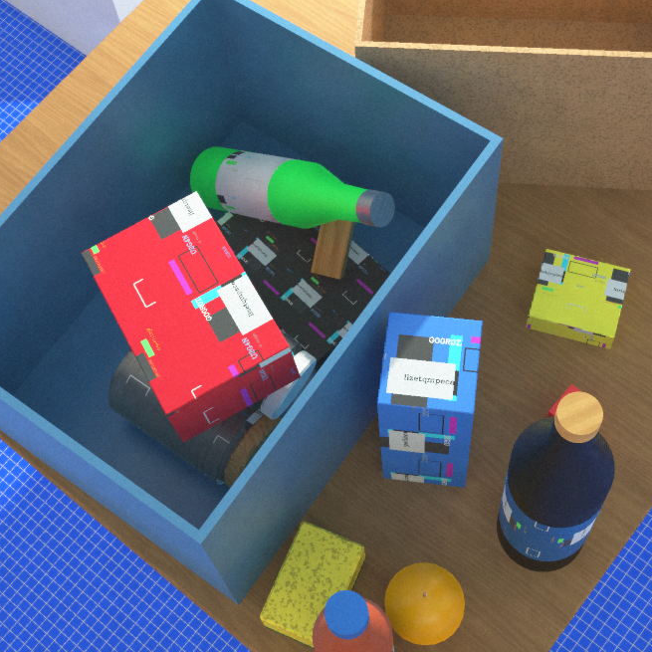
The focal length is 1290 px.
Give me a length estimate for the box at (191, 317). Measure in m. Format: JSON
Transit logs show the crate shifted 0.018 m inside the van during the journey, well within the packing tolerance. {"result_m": 0.174}
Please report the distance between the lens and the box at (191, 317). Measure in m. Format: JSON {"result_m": 1.01}
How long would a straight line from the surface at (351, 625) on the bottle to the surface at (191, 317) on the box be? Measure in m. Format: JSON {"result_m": 0.272}
